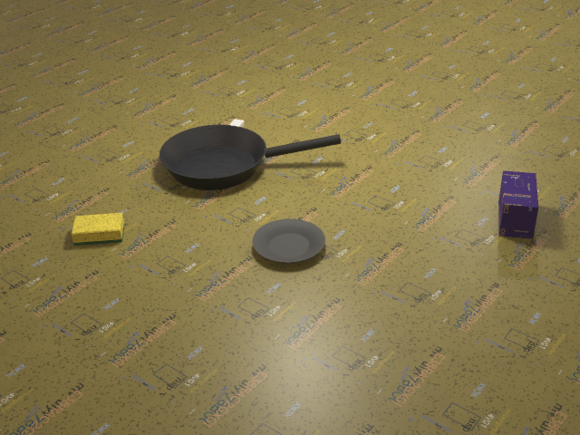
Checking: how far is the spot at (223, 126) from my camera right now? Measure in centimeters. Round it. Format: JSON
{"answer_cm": 190}

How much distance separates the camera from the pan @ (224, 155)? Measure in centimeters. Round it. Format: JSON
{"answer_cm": 187}

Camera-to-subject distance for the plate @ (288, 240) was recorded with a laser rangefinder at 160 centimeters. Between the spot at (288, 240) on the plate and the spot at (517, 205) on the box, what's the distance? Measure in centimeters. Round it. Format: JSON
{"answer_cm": 45}

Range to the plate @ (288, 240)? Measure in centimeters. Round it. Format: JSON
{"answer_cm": 160}

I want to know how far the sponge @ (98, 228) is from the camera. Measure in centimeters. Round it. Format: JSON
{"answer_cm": 160}

